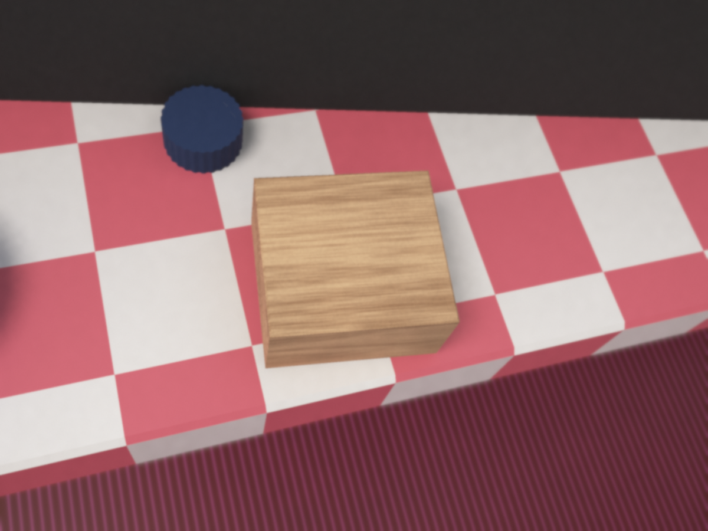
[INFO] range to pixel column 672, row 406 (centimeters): 115
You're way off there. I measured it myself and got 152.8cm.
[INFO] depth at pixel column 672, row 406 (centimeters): 152.8
